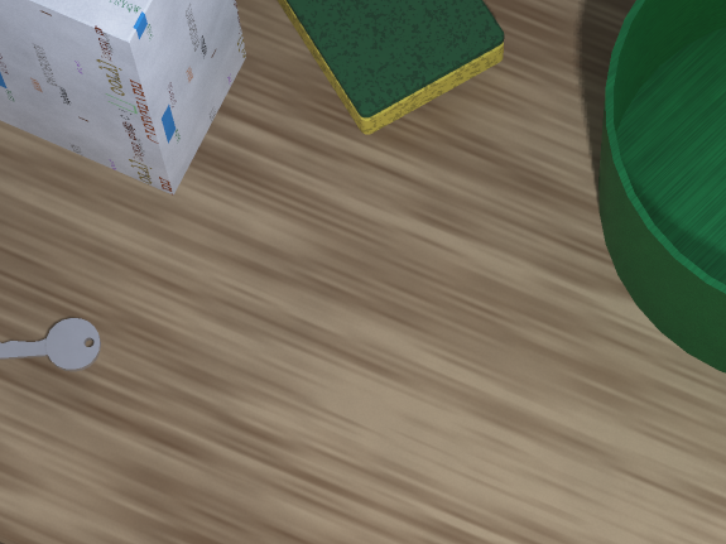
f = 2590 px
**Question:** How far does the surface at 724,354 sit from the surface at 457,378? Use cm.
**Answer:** 10.7 centimetres.

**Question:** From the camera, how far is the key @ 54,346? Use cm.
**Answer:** 103.9 centimetres.

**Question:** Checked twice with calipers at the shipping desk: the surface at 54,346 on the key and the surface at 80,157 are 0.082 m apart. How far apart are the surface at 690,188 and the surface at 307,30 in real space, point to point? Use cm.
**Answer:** 16.8 centimetres.

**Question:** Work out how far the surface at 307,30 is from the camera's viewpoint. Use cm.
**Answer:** 105.1 centimetres.

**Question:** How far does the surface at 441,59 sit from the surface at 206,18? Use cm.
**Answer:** 10.6 centimetres.

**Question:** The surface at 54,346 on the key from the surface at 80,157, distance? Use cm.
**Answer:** 8.2 centimetres.

